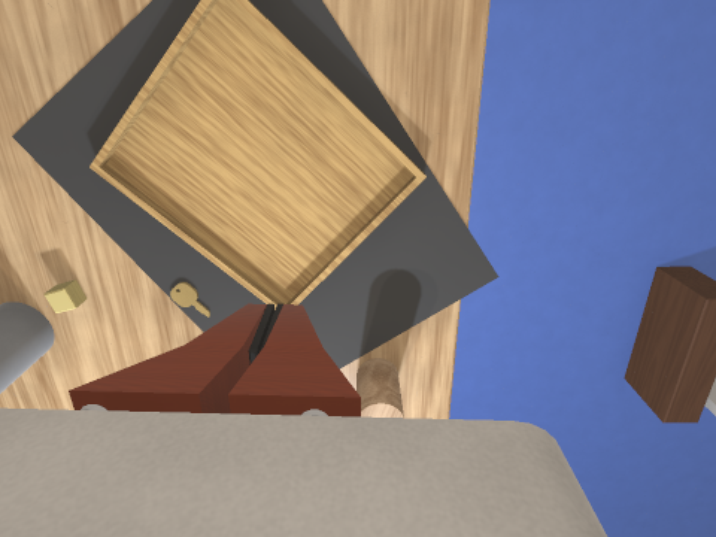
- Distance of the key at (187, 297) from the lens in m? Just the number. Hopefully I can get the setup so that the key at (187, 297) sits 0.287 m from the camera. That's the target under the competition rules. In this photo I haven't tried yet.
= 0.43
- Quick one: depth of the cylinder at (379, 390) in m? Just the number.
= 0.417
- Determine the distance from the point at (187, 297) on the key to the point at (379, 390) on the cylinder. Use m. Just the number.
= 0.207
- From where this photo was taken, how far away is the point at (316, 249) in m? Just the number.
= 0.41
